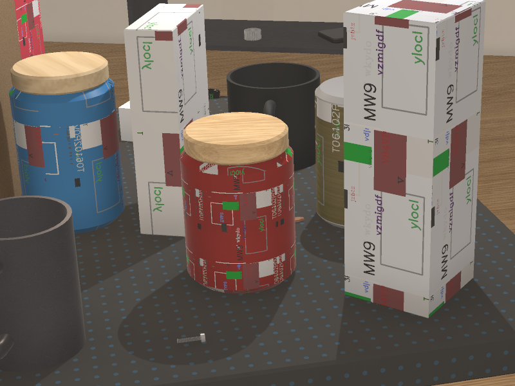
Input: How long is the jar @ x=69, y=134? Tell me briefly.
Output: It's 0.149 metres long.
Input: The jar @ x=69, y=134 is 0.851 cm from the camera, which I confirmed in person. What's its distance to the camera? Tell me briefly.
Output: It looks closer to 0.851 metres, so I'd double-check that 0.851 cm.
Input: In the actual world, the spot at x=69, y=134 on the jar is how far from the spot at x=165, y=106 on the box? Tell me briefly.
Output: They're about 0.08 metres apart.
